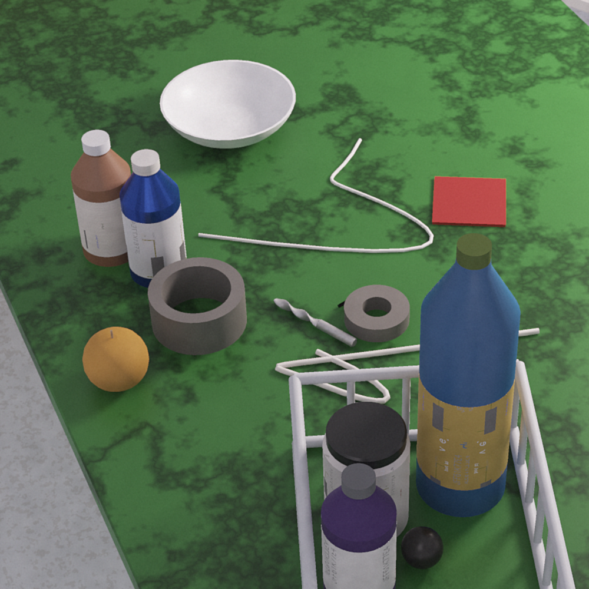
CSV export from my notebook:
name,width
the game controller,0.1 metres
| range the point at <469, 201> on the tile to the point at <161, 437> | 0.5 metres |
